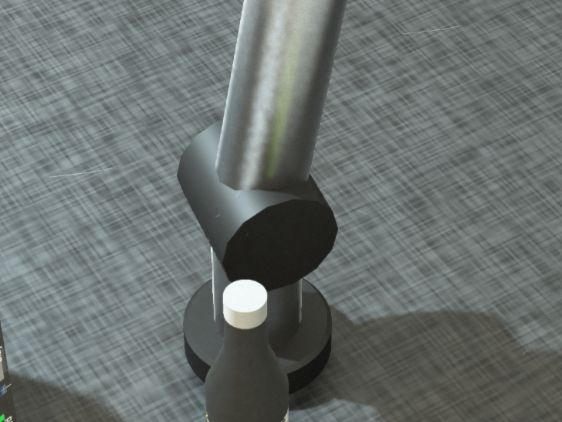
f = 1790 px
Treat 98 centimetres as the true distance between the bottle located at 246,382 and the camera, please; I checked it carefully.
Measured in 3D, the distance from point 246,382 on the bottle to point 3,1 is 55 centimetres.
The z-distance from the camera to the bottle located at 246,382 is 98 centimetres.
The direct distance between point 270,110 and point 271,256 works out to 10 centimetres.
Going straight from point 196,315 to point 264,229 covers 14 centimetres.
